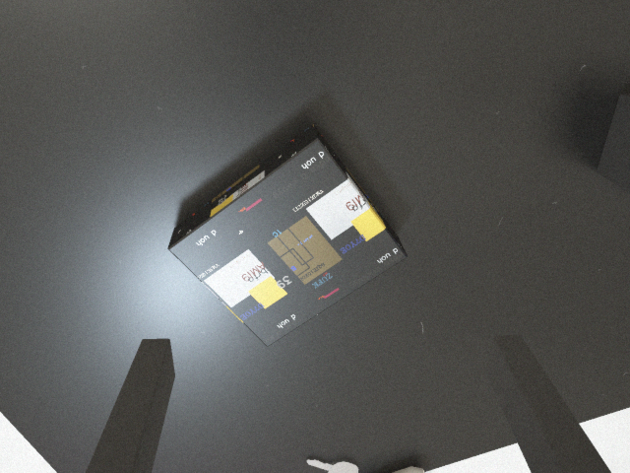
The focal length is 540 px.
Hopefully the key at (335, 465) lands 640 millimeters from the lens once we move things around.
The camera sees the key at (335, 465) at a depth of 368 millimeters.
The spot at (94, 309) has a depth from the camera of 297 millimeters.
